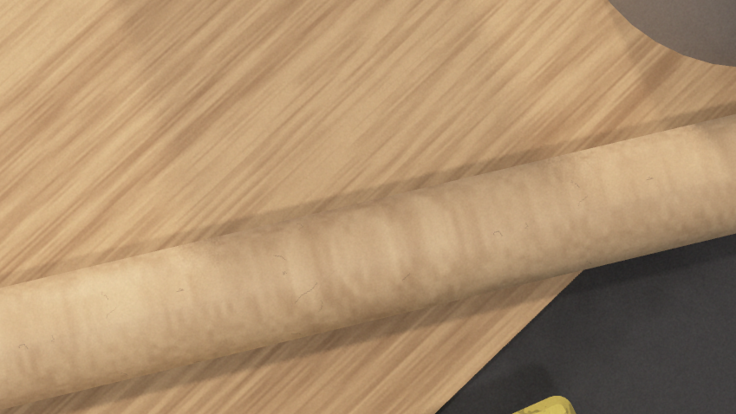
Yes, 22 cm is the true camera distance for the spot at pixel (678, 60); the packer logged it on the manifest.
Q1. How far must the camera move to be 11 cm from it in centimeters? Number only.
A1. 11

